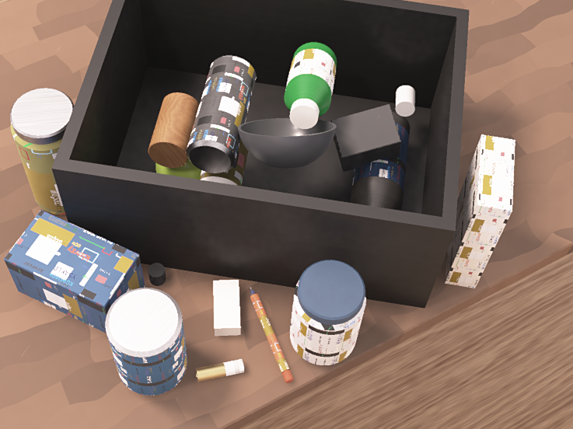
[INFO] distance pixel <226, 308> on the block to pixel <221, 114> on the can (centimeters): 21
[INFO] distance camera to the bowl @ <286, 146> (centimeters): 91.4
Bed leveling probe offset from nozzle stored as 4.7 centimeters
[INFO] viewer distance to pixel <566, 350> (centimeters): 198.2
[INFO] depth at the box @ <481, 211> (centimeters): 90.2
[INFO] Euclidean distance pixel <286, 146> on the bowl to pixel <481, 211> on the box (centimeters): 20.6
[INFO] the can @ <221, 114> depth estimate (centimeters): 96
